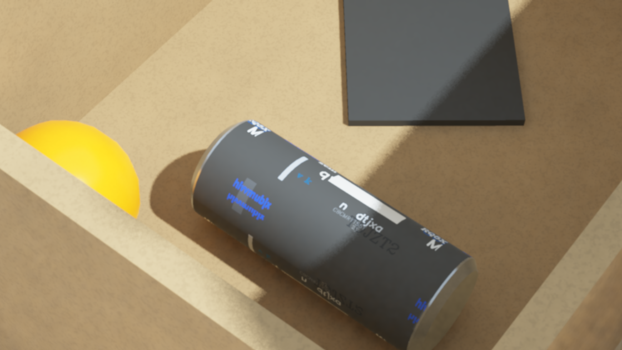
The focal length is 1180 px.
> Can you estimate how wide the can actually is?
Close to 5.2 cm.
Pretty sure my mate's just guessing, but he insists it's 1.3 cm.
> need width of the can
Approximately 5.2 cm.
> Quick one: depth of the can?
Looks like 52.2 cm.
